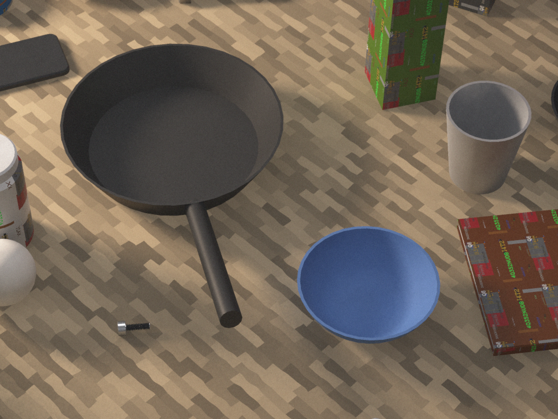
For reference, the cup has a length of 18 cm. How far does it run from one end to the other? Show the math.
Actual size = 18.0 cm, as given
So the length is 18.0 cm.
